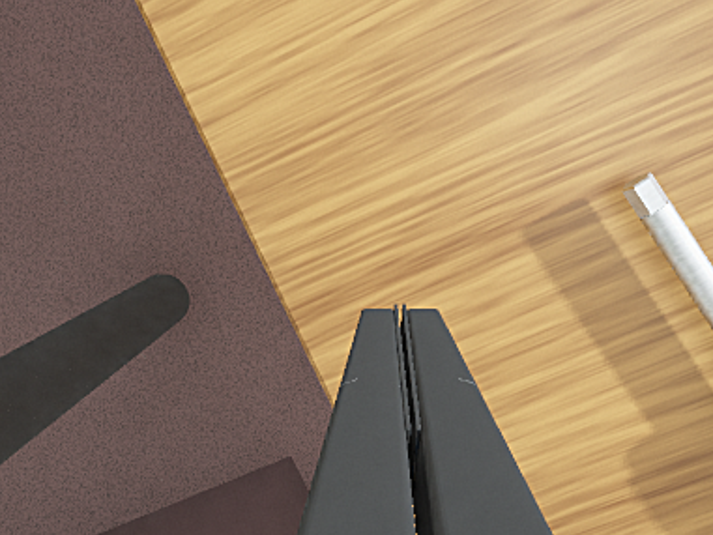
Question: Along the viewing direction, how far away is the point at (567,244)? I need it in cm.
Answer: Roughly 21.8 centimetres from the viewpoint.

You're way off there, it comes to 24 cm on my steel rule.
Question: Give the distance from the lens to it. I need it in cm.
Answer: 24 centimetres, going by the figure you gave.

